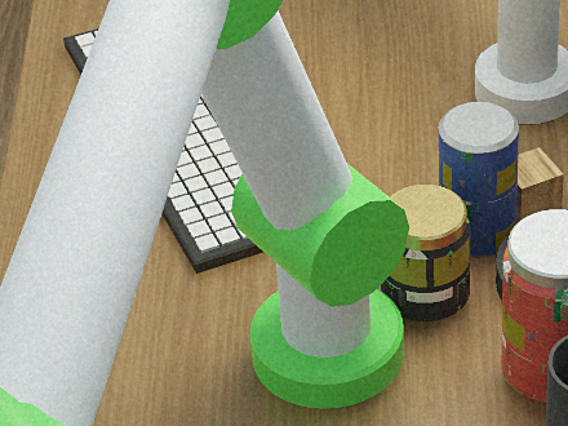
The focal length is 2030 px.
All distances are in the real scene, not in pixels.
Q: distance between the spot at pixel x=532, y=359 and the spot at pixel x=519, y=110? 0.35 m
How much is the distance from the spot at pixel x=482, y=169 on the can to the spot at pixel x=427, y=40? 0.33 m
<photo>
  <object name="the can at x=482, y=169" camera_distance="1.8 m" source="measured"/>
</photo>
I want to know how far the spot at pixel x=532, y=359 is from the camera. 1.69 m
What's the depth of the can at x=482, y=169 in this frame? 1.8 m
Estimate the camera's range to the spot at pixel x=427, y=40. 2.13 m
